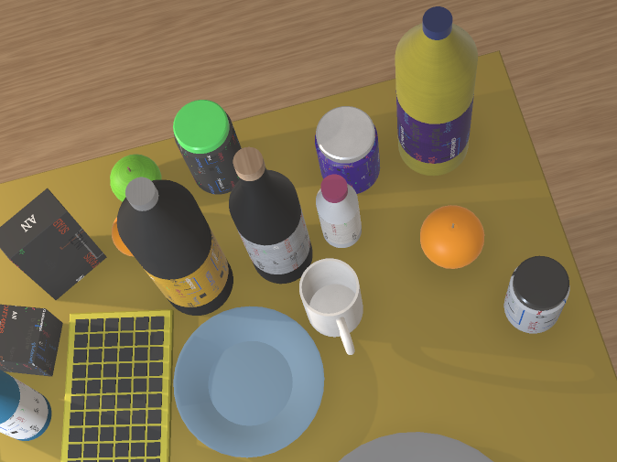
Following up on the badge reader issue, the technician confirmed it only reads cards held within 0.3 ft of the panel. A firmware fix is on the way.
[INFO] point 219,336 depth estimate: 4.3 ft
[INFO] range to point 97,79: 7.2 ft
